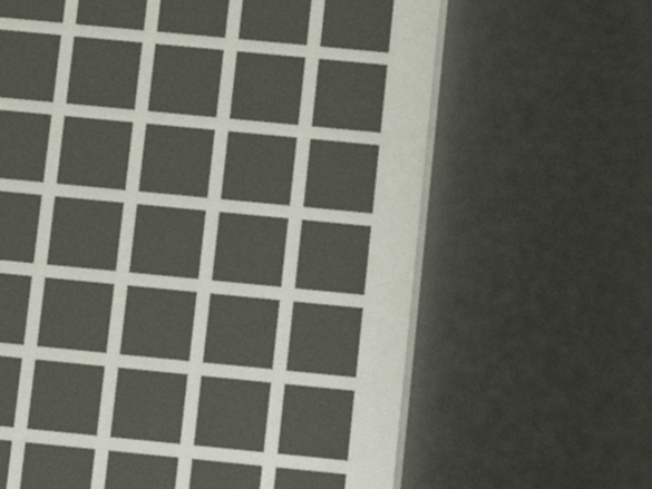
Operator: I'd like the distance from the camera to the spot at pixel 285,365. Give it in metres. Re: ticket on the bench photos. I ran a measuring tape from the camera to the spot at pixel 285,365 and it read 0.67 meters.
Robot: 0.67
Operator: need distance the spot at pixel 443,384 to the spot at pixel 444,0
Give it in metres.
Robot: 0.099
